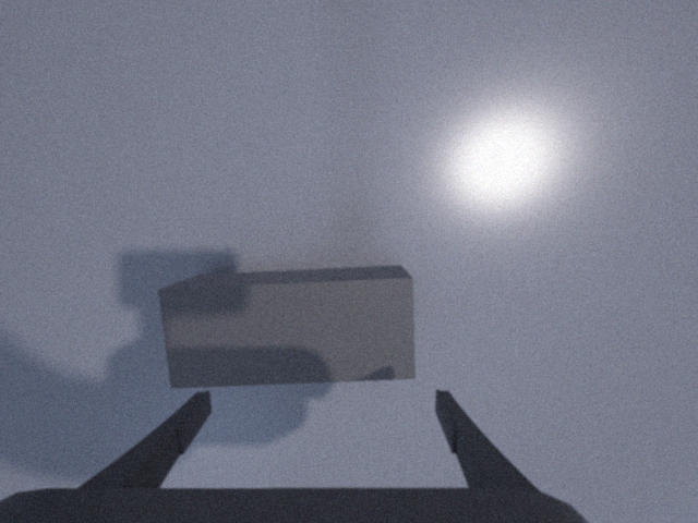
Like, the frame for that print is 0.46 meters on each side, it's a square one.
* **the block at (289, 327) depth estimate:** 0.13 meters
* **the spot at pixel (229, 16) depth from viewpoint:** 0.15 meters
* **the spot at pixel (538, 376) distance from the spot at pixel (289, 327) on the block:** 0.13 meters
